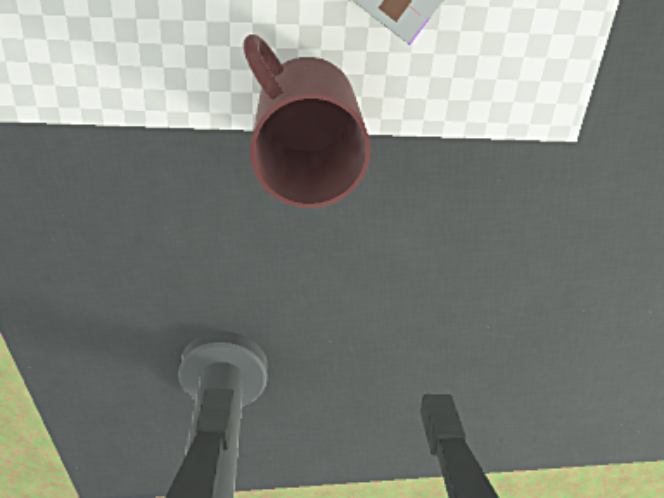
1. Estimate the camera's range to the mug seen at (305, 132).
46.3 centimetres
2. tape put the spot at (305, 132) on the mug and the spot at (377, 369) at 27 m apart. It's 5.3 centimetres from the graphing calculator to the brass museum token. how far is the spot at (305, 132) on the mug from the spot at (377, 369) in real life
Roughly 26.9 centimetres. The 27 m figure must have the wrong number or unit.
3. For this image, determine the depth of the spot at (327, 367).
59.6 centimetres
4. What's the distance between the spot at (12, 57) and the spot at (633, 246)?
54.9 centimetres
